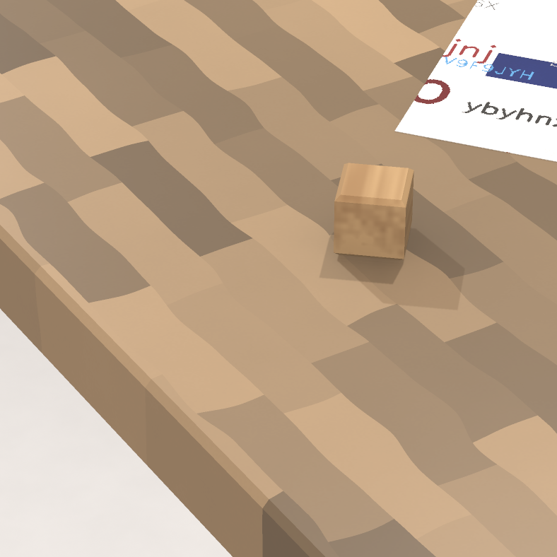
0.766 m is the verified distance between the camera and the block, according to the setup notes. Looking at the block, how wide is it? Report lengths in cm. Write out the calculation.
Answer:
Depth = 76.6 cm, as given
Edge pixels: (334, 208), (411, 214)
Apparent span = sqrt((411 - 334)^2 + (214 - 208)^2) = 77 px
Focal length ≈ 2760 px
Actual span = depth * apparent span / focal length = 76.6 * 77 / 2760 = 2.1 cm
